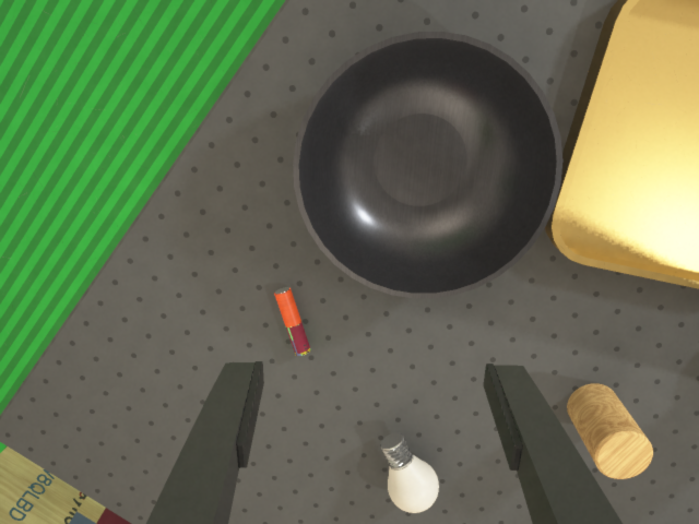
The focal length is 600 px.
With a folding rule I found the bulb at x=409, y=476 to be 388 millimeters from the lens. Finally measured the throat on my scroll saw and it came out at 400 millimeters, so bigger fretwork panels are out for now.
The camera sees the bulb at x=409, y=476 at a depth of 388 millimeters.
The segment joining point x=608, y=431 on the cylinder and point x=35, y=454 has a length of 382 millimeters.
